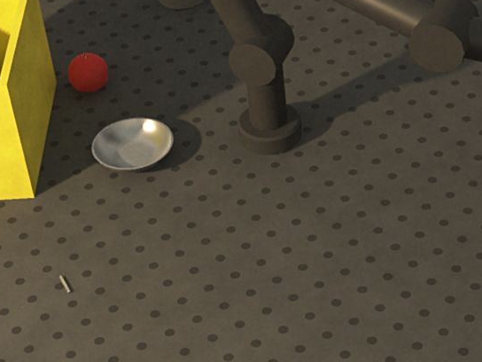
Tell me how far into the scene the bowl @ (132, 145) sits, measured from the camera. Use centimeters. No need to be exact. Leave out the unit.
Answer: 231
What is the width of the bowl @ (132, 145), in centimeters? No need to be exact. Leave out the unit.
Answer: 13
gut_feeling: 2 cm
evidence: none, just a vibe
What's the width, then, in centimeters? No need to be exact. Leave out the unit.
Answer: 13
